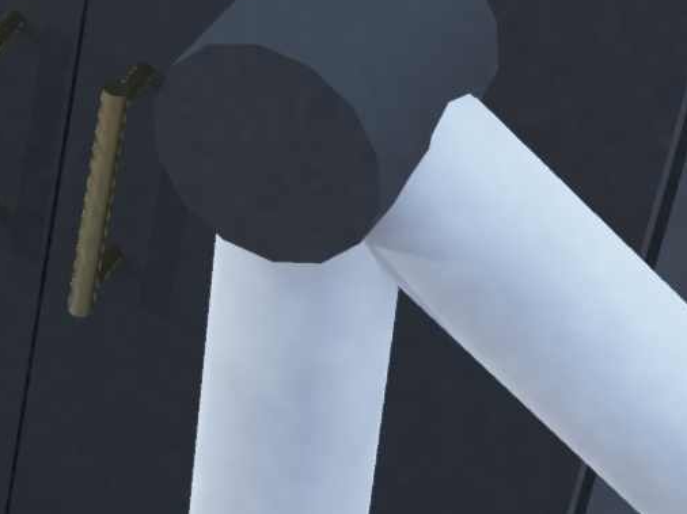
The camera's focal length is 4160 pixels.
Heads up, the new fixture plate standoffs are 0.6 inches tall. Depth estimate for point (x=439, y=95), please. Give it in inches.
43.5 inches

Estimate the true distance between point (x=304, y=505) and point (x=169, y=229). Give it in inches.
22.9 inches

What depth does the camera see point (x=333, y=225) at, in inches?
43.1 inches

